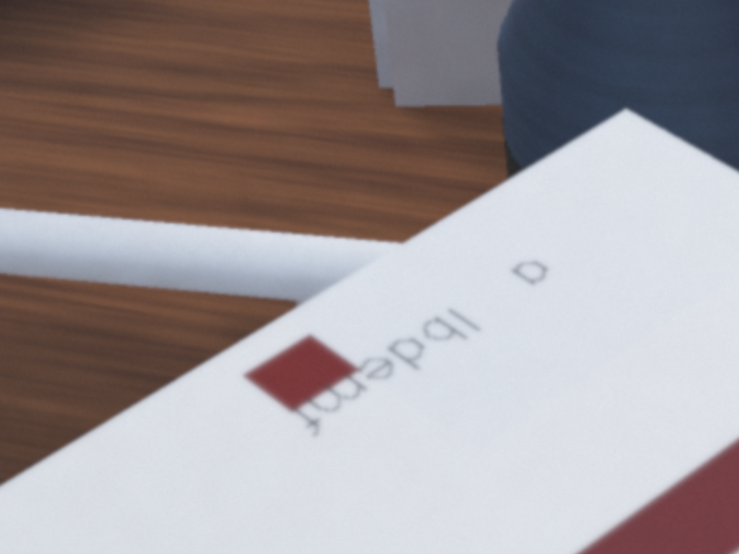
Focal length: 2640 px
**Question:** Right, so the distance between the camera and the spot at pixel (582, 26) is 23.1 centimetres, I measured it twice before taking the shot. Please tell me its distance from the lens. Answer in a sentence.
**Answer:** The camera sees the spot at pixel (582, 26) at a depth of 23.1 centimetres.

